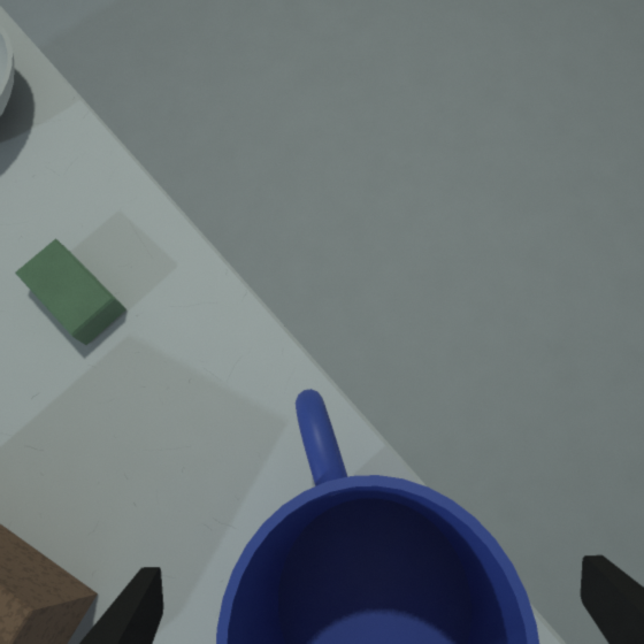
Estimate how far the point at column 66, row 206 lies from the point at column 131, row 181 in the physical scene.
around 40 mm
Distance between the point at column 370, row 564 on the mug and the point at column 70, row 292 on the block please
around 189 mm
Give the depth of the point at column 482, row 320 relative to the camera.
around 1004 mm
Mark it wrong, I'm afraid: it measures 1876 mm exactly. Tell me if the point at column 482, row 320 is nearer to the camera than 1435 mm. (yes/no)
no
